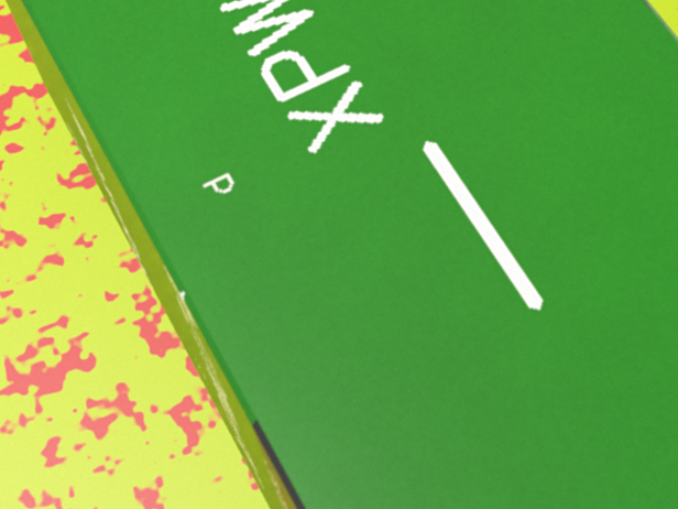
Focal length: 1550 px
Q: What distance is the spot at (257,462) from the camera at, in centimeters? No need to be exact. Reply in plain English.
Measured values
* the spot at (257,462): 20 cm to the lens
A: In camera coordinates, the spot at (257,462) has a depth of 20 cm.
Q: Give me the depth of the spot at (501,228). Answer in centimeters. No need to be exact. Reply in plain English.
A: Measured from the camera, the spot at (501,228) is 18 cm away.
